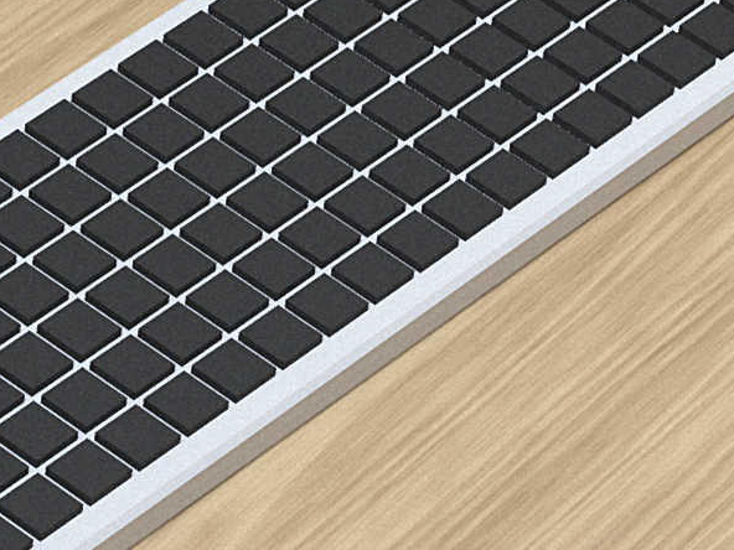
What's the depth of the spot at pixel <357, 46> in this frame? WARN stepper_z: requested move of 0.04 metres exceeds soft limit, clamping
1.88 metres
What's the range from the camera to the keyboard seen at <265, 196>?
1.82 metres
